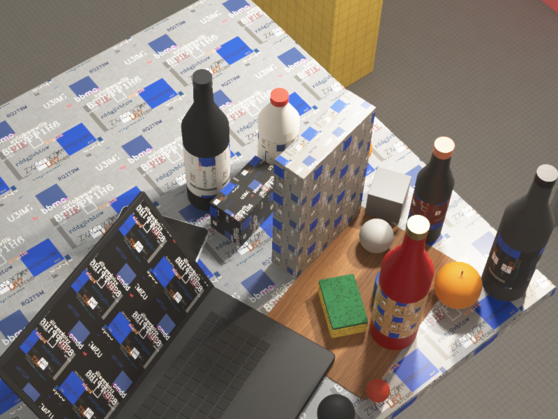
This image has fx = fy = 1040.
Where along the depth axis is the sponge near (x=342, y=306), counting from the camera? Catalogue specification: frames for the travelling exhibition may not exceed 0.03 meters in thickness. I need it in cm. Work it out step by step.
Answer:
Actual span ~ 6.2 cm
Edge pixels: (324, 310), (361, 300)
Apparent span = sqrt((361 - 324)**2 + (310 - 300)**2) = 38 px
Distance from the camera = focal length * actual span / apparent span = 1040 * 6.2 / 38 = 169.7 cm
